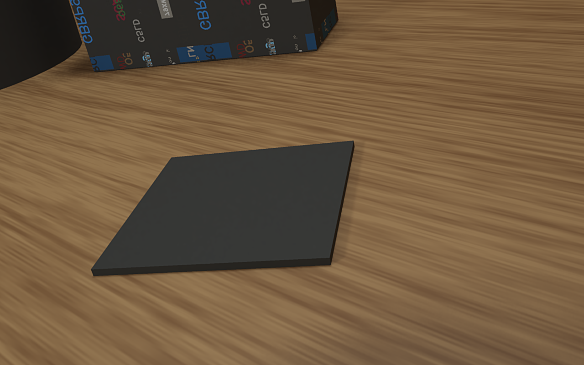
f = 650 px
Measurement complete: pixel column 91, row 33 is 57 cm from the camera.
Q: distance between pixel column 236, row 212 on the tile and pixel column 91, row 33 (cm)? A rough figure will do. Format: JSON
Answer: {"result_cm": 34}
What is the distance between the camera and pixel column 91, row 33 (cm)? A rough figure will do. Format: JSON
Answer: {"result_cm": 57}
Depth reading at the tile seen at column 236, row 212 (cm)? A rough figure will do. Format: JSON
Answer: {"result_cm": 31}
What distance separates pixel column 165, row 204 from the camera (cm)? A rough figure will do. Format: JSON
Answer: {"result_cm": 33}
